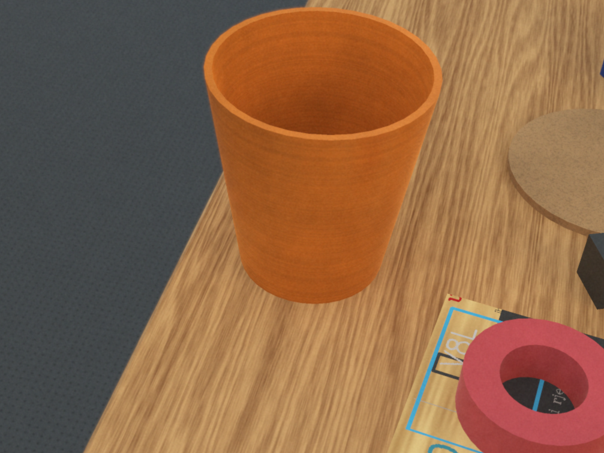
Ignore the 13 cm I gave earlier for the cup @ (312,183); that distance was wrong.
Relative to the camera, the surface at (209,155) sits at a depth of 196 cm.
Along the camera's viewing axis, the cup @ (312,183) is 35 cm out.
